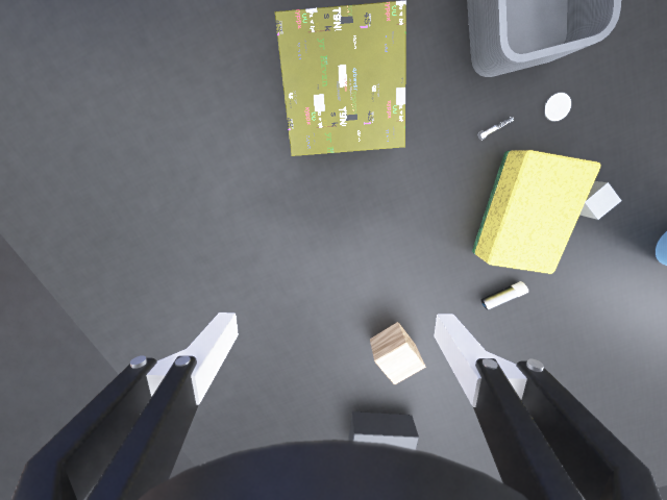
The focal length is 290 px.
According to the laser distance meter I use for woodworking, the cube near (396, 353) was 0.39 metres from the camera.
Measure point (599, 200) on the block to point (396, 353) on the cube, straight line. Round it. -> Around 0.31 metres
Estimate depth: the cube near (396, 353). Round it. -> 0.39 metres
